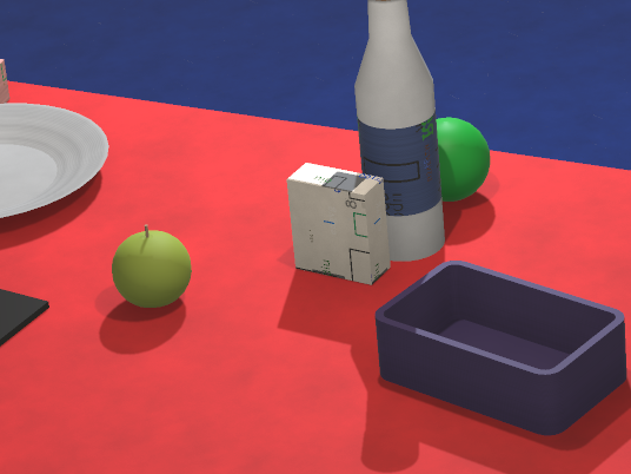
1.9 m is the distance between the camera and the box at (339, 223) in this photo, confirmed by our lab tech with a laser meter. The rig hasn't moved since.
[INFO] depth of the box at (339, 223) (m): 1.9
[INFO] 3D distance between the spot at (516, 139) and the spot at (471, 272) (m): 1.4
